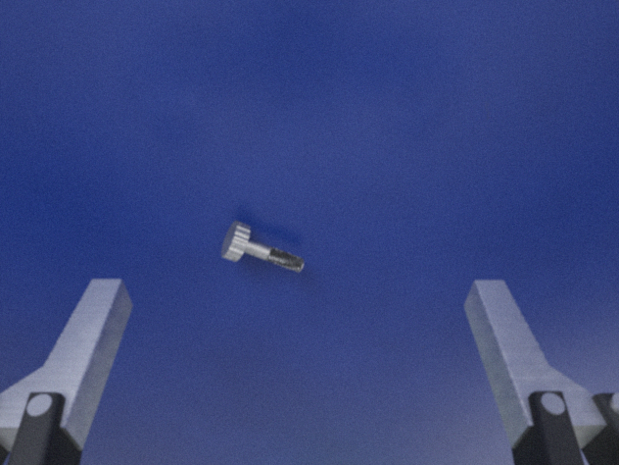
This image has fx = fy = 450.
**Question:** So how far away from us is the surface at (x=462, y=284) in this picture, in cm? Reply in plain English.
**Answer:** 19.7 cm from the camera.

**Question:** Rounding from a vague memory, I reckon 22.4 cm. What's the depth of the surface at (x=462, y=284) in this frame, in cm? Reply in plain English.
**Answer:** 19.7 cm.

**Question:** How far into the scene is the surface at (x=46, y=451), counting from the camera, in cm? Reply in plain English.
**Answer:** Approximately 8.4 cm.

